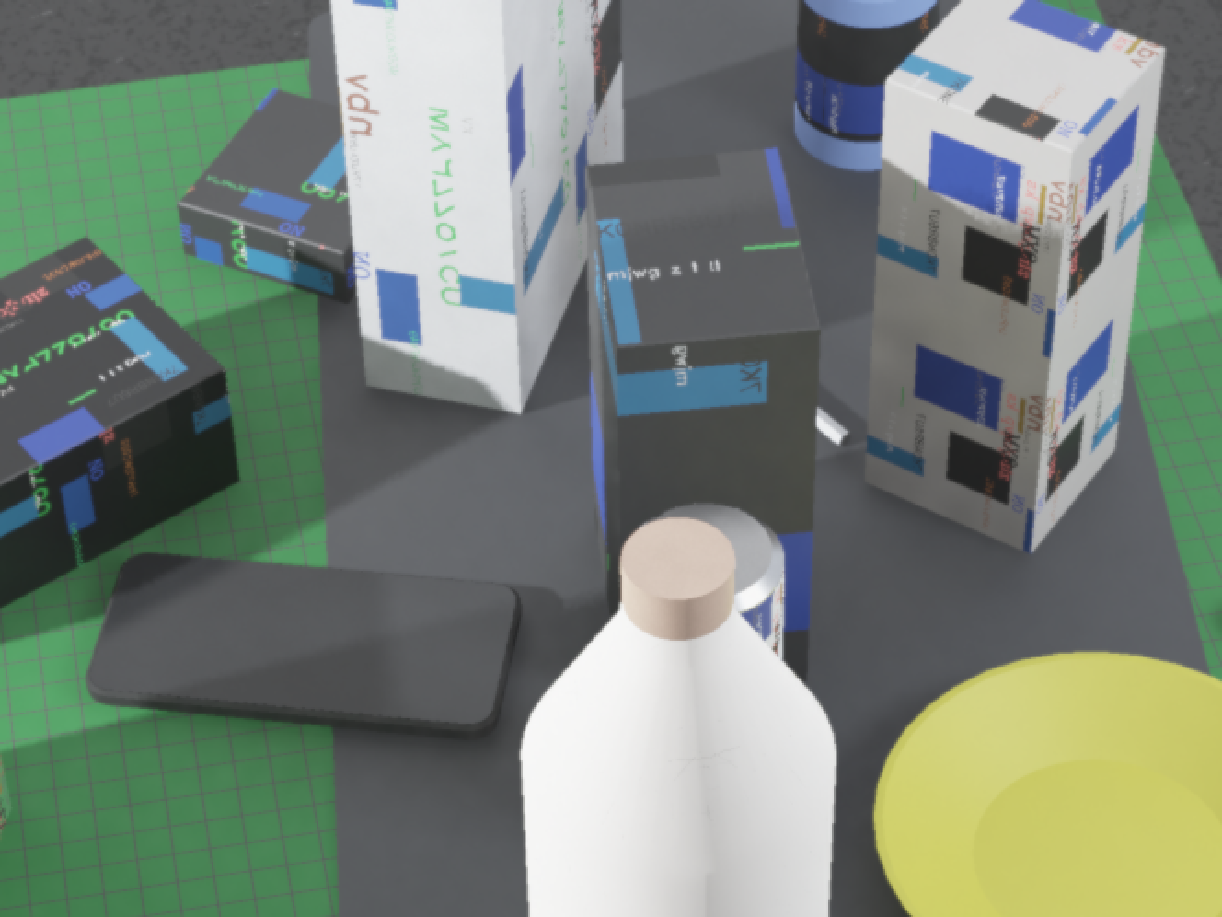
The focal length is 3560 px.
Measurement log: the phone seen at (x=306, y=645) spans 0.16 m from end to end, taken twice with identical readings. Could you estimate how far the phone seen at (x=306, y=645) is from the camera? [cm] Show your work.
Real span = 16.0 cm, as given
Opposite edges: (101, 625), (510, 664)
Apparent span = √((510 − 101)² + (664 − 625)²) = 411 px
Depth = focal length × real span ÷ apparent span = 3560 × 16.0 ÷ 411 = 138.6 cm
